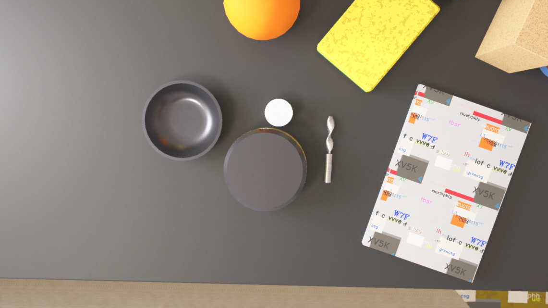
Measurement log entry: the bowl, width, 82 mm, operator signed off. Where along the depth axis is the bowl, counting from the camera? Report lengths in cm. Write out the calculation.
True span = 8.2 cm (your figure)
Edge pixels: (153, 92), (210, 148)
Span in pixels = √((210 − 153)² + (148 − 92)²) = 80 px
Focal length ≈ 490 px
Distance from the camera = focal length × true span ÷ span in pixels = 490 × 8.2 ÷ 80 = 50.2 cm
